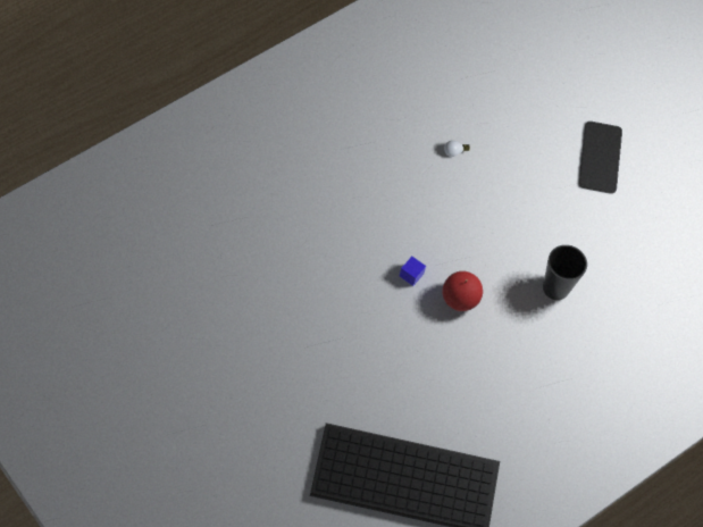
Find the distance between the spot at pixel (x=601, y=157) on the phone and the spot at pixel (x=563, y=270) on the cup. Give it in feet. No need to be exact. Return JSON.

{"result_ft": 1}

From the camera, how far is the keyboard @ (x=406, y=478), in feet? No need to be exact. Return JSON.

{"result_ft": 9}

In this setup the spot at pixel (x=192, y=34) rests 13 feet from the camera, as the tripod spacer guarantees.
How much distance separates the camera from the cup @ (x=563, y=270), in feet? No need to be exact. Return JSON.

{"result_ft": 10}

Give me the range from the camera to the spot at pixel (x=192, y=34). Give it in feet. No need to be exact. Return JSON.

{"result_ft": 13}

